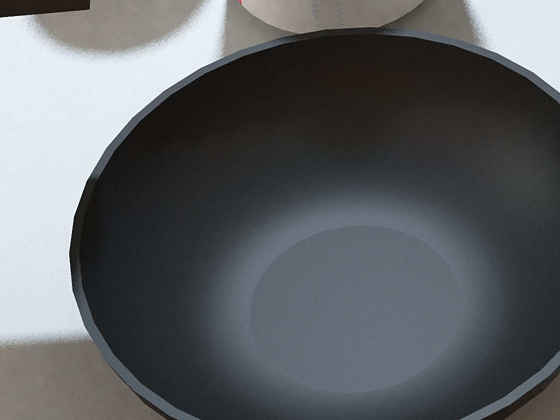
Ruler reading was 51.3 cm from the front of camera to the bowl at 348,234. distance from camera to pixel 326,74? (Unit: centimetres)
52 cm
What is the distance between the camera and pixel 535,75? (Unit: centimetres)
49.9 cm
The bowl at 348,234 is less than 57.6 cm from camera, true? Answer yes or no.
Yes
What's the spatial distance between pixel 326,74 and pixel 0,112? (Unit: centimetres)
9.2 cm
